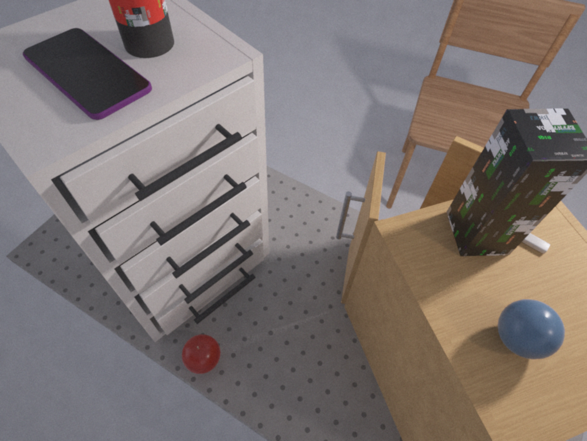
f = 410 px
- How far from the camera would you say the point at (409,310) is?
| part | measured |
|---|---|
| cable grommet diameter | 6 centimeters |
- 56 centimeters
